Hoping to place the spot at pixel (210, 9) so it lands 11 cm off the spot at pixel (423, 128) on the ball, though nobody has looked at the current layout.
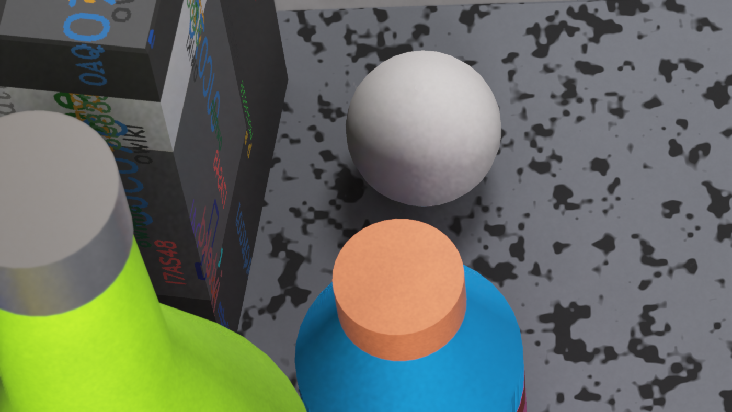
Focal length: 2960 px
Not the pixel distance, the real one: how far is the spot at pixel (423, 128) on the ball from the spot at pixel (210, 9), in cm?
8.8 centimetres
